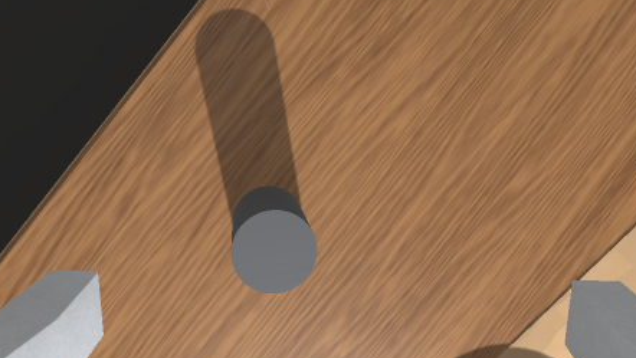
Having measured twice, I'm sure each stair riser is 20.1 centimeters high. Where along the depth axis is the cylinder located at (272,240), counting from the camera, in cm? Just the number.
22.6
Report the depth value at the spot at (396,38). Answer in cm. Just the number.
27
